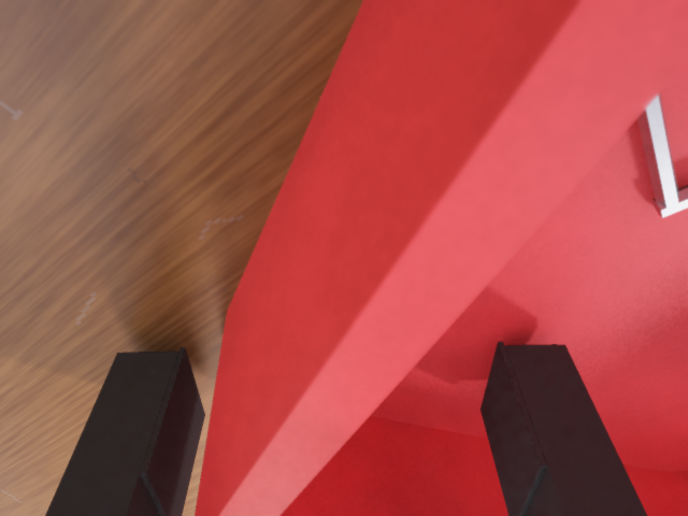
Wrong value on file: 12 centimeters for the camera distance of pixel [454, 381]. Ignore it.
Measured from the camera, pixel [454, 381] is 11.9 centimeters away.
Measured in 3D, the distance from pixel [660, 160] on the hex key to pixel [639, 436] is 10 centimeters.
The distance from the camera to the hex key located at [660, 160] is 7.6 centimeters.
